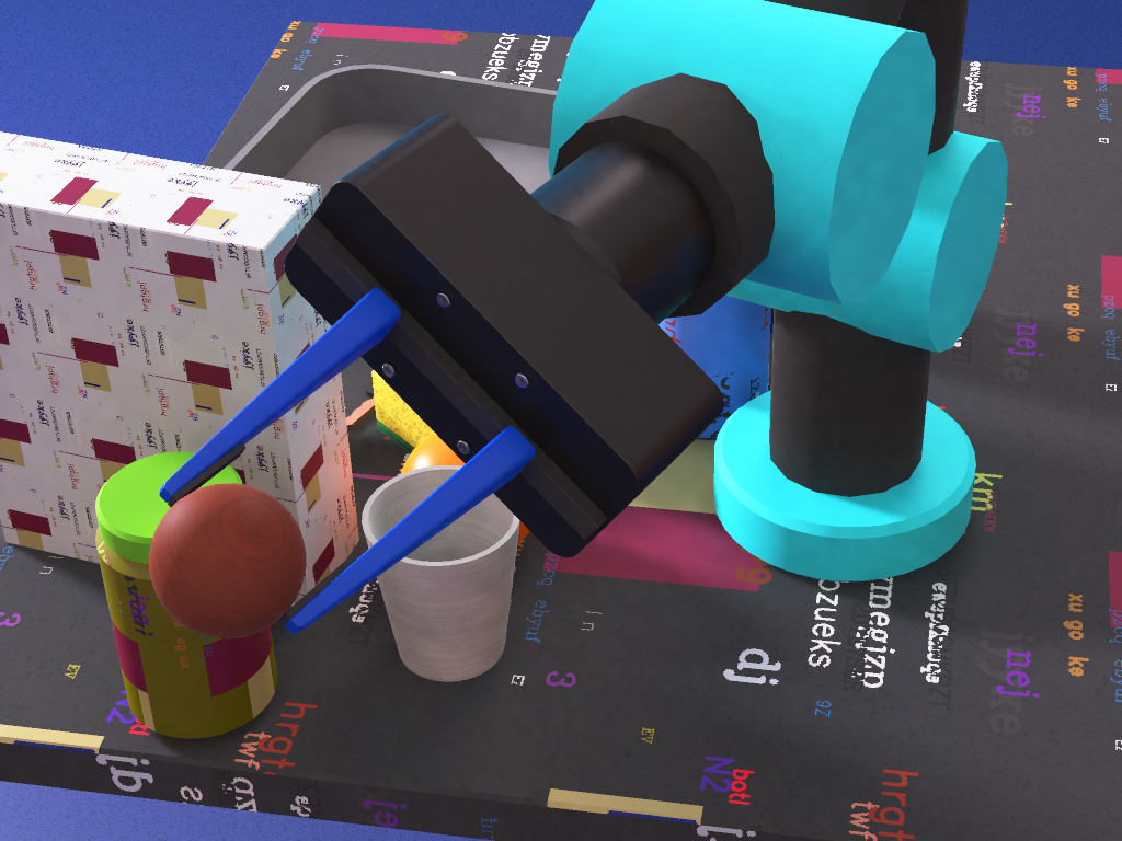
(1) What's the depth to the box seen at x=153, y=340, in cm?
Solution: ~98.3 cm.
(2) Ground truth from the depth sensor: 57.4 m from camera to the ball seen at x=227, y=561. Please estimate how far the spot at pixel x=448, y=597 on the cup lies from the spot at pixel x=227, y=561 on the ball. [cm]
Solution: ~40.1 cm.
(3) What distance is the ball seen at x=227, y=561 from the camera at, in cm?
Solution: That 57.4 m doesn't fit this picture. I'd estimate 57.4 cm.
